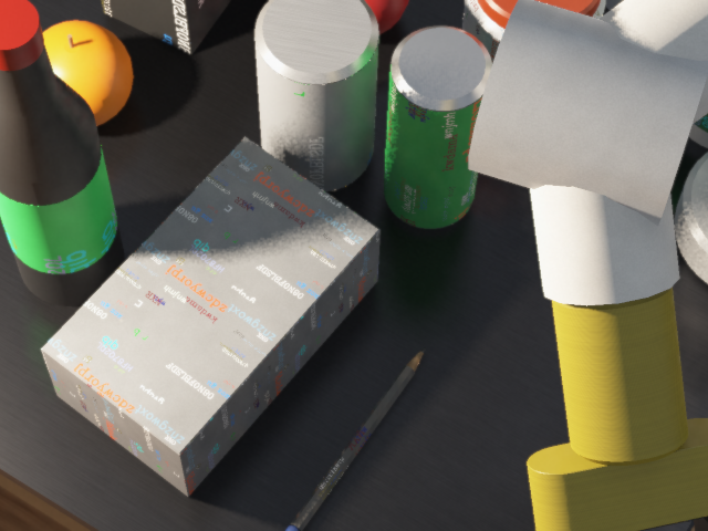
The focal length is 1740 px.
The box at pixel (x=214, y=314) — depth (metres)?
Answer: The range from the camera to the box at pixel (x=214, y=314) is 0.91m.
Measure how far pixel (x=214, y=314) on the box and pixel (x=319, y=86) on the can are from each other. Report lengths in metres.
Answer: From pixel (x=214, y=314) on the box to pixel (x=319, y=86) on the can it is 0.13m.
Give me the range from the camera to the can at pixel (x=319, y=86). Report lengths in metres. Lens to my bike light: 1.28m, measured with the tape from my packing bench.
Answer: The camera sees the can at pixel (x=319, y=86) at a depth of 0.91m.
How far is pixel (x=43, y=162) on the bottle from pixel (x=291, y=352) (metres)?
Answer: The direct distance between pixel (x=43, y=162) on the bottle and pixel (x=291, y=352) works out to 0.17m.
